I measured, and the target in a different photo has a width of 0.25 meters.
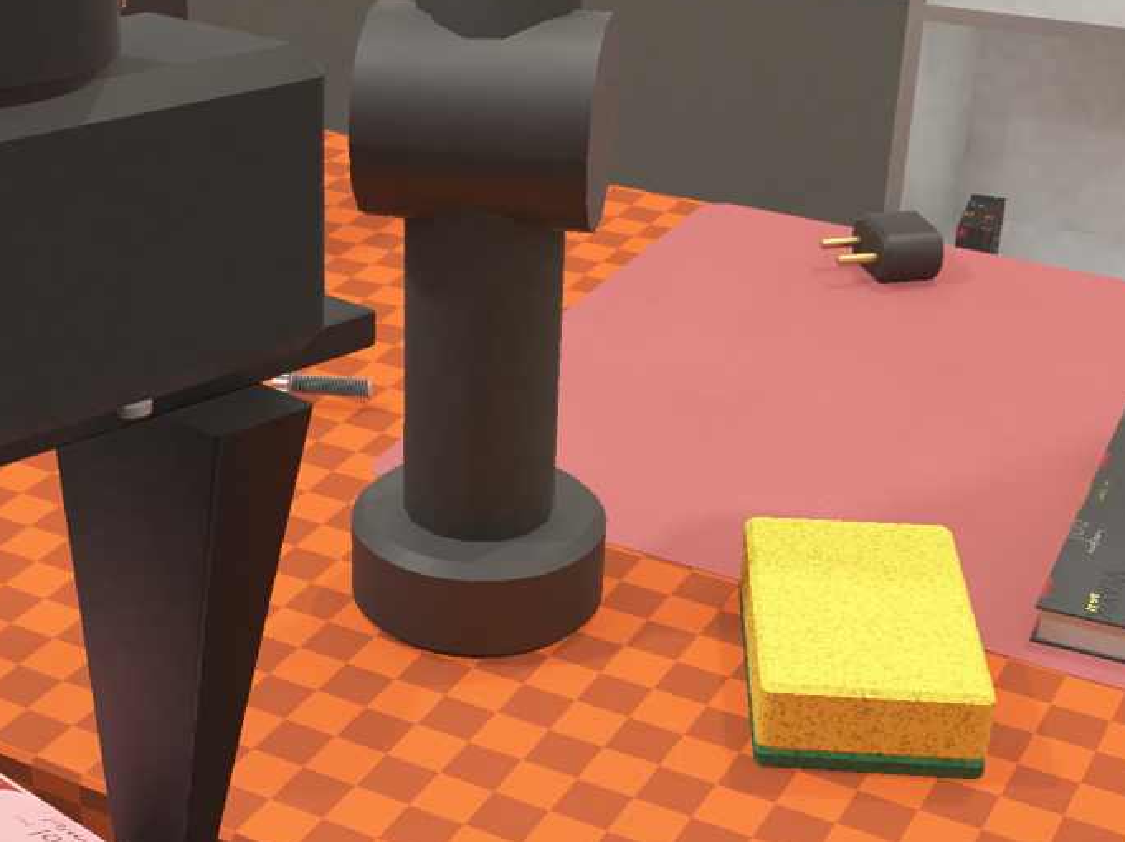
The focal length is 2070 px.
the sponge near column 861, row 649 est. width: 0.068 meters.
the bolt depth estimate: 0.805 meters.
